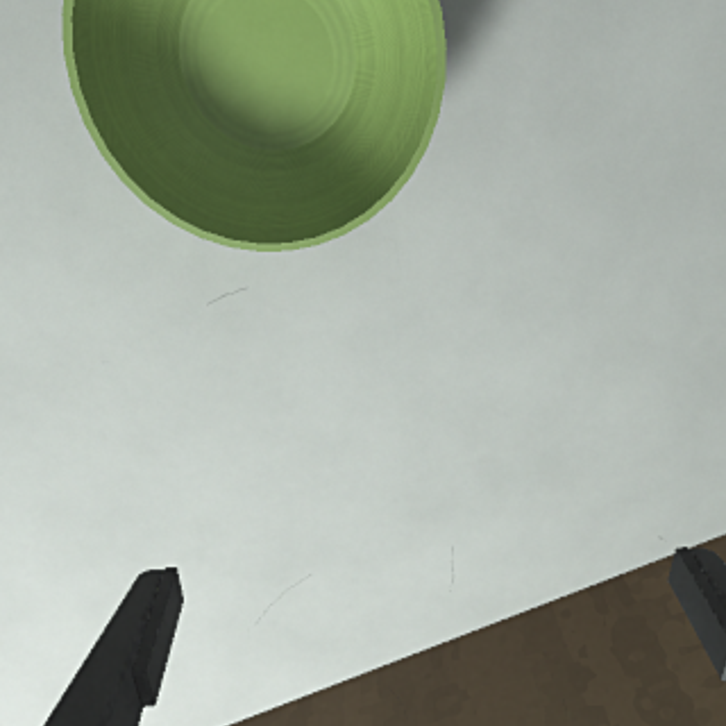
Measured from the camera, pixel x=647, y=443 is 363 millimeters away.
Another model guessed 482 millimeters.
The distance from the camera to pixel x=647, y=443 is 363 millimeters.
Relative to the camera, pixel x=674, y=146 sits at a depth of 297 millimeters.
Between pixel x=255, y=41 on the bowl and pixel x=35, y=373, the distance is 177 millimeters.
